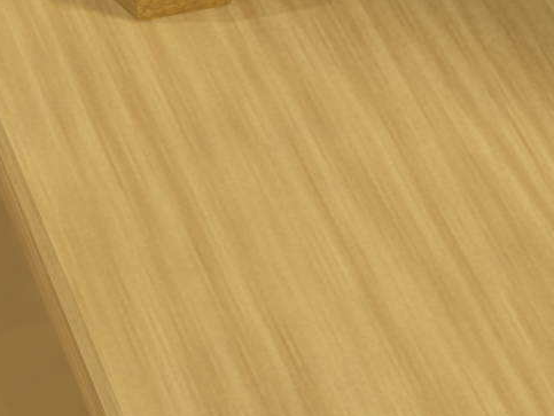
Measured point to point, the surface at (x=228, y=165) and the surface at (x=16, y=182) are 32 mm apart.
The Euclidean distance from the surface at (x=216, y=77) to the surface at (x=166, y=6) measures 15 mm.
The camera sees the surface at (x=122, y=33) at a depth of 324 mm.
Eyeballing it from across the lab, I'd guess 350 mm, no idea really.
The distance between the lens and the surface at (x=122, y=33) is 324 mm.
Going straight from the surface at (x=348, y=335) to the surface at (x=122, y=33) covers 65 mm.
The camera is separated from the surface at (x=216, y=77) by 319 mm.
